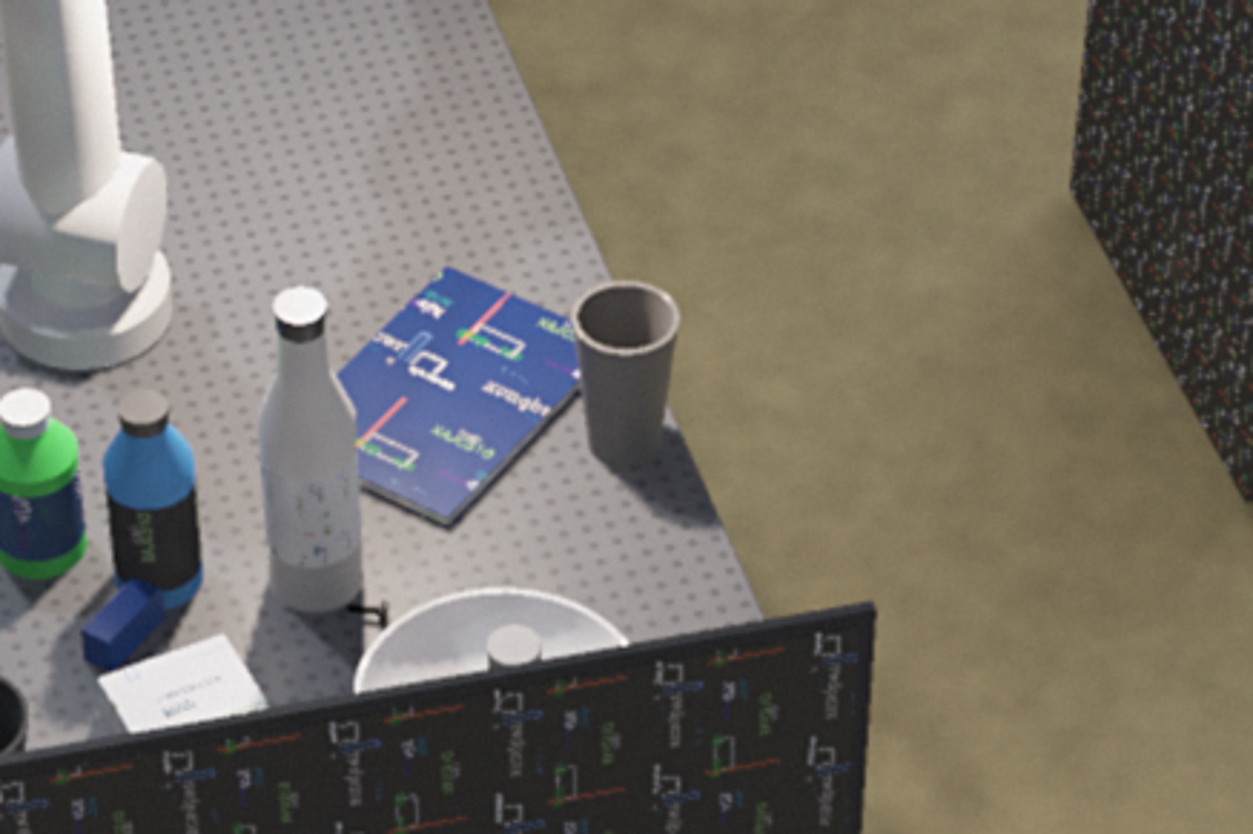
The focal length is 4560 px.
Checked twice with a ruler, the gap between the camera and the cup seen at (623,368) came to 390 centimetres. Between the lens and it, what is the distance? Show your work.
Depth ≈ 390.0 cm, as given
No estimate is needed, so the answer is 390.0 cm.
